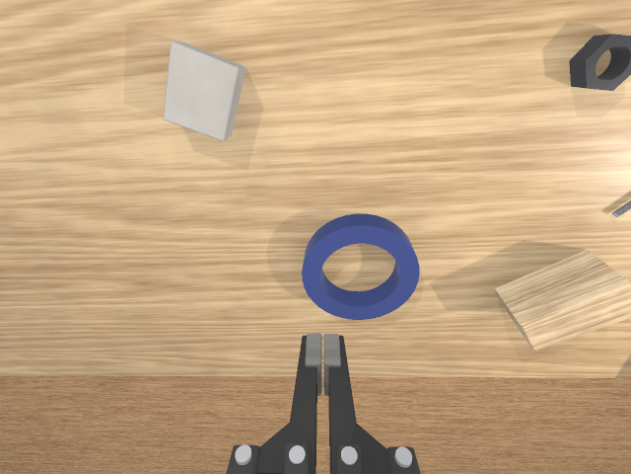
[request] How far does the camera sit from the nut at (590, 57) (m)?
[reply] approximately 0.21 meters
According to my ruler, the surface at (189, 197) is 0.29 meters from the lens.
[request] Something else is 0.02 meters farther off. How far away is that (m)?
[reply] 0.31 meters
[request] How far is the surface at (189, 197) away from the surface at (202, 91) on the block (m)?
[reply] approximately 0.1 meters
